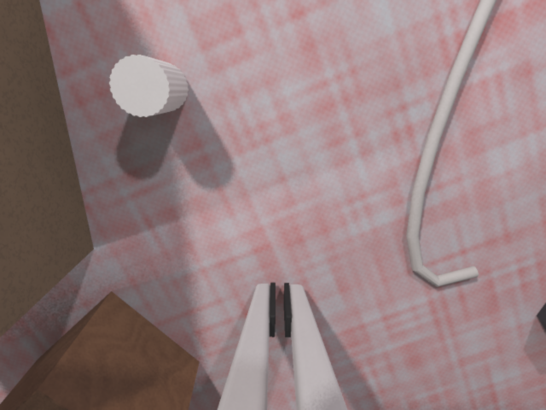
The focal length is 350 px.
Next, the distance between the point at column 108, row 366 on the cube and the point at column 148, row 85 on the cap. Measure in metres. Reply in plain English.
The straight-line distance between the point at column 108, row 366 on the cube and the point at column 148, row 85 on the cap is 0.096 meters.

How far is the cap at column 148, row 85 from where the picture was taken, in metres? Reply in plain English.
Measured from the camera, the cap at column 148, row 85 is 0.097 meters away.

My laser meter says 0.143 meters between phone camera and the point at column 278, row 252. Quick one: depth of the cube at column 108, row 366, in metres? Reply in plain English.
The depth of the cube at column 108, row 366 is 0.12 meters.

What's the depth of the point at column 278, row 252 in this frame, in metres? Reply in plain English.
The distance from the camera to the point at column 278, row 252 is 0.143 meters.

